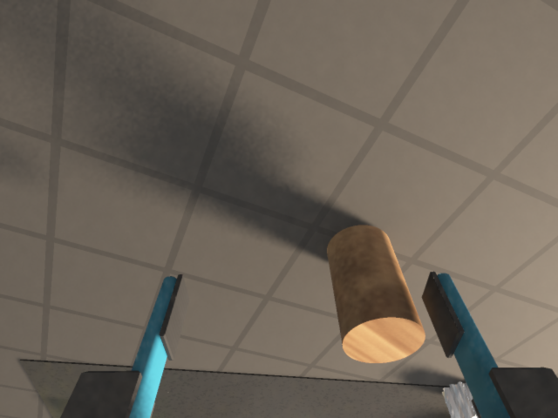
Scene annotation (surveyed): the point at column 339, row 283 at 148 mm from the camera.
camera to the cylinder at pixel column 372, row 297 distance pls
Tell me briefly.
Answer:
132 mm.
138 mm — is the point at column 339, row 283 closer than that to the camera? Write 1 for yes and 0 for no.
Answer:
0
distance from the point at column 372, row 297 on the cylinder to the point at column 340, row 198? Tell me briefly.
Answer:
Straight line: 45 mm.
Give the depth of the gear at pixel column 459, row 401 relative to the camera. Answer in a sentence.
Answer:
It's 249 mm away.
